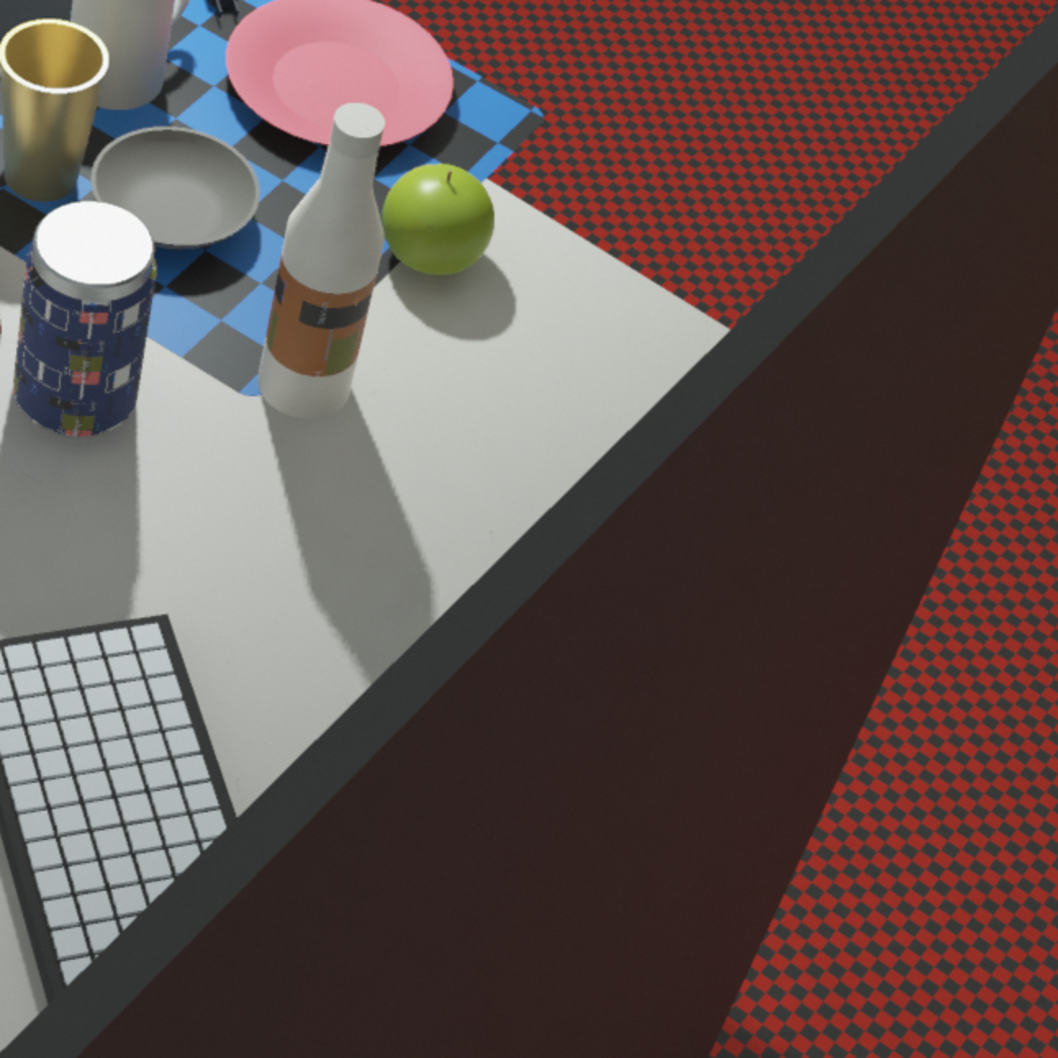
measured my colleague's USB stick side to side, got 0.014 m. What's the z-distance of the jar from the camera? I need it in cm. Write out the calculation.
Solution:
Actual size ≈ 7.7 cm
Edges: (21, 311), (148, 327)
Size in the image = √((148 − 21)² + (327 − 311)²) = 128 px
Focal length ≈ 3010 px
Depth = focal length × actual size / size in the image = 3010 × 7.7 / 128 = 181.1 cm
